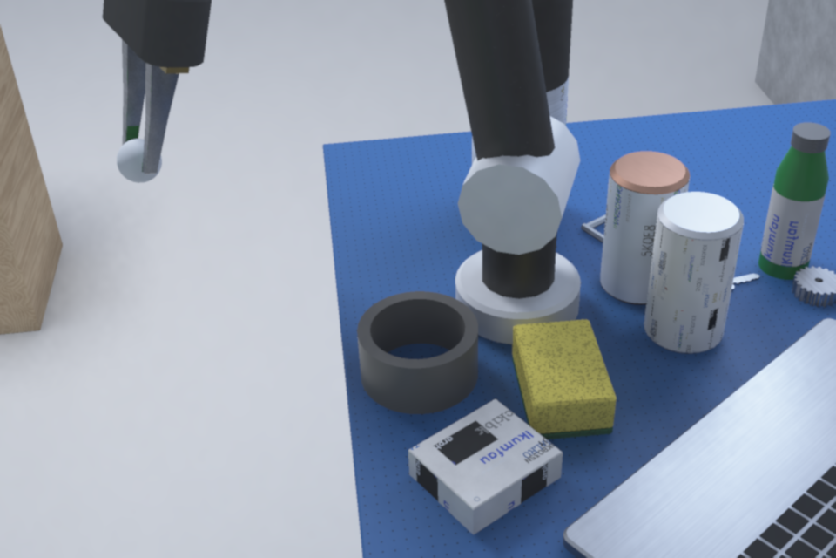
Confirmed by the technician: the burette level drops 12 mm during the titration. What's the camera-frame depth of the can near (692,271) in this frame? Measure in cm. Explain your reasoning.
Real size ≈ 13.3 cm
Edges: (683, 353), (703, 192)
Apparent size = √((703 − 683)² + (353 − 192)²) = 162 px
Focal length ≈ 1060 px
Distance = focal length × real size ÷ apparent size = 1060 × 13.3 ÷ 162 = 87.0 cm
